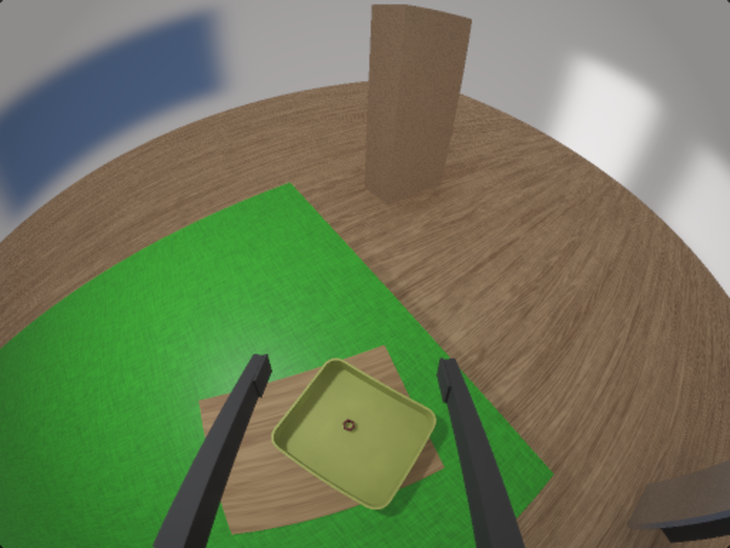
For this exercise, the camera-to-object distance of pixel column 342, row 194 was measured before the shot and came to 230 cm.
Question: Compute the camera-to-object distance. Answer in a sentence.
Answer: No need to estimate: it's 230 cm.

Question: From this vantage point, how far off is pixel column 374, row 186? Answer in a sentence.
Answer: That's 224.4 cm.

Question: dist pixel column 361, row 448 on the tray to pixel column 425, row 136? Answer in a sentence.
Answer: I get 205.2 cm.

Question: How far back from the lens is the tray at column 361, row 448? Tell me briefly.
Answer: 41 cm from the camera.

